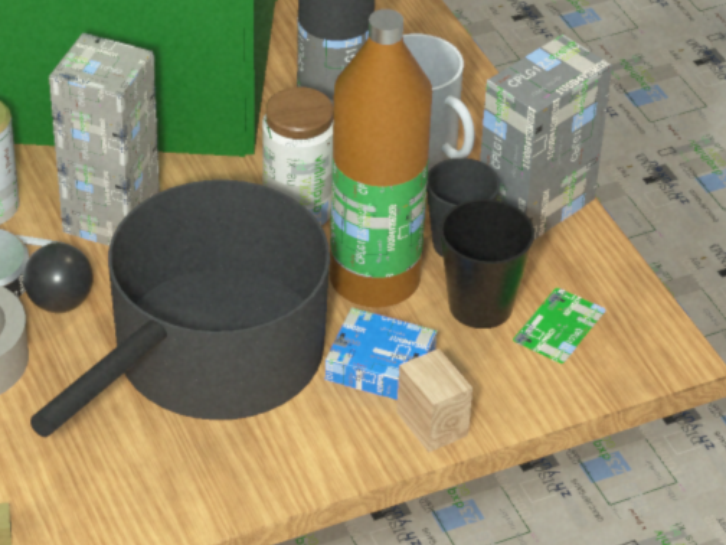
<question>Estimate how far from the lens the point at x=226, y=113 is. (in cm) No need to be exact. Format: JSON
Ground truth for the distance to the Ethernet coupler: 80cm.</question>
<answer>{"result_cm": 222}</answer>
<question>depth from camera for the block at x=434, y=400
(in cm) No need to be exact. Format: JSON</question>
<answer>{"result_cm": 194}</answer>
